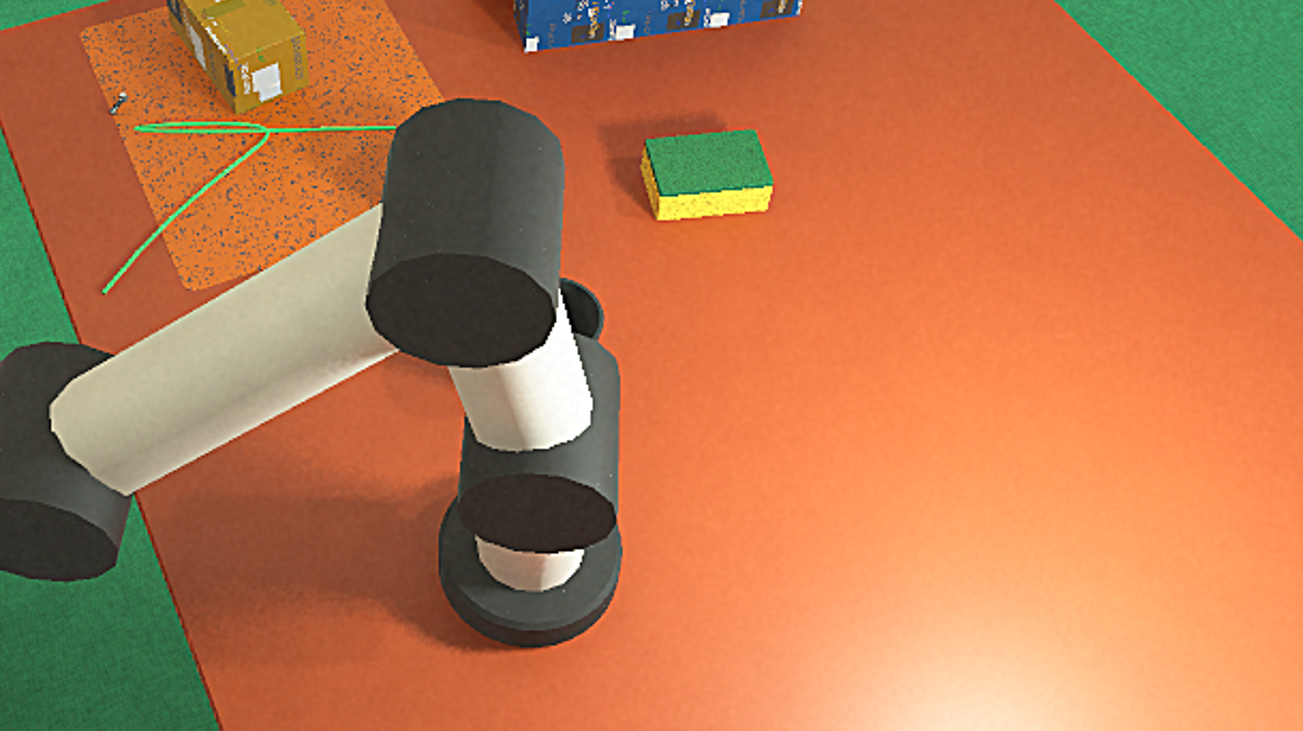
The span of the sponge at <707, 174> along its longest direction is 0.1 m.
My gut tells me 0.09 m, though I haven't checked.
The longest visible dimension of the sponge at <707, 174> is 0.1 m.
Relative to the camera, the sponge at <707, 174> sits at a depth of 1.31 m.
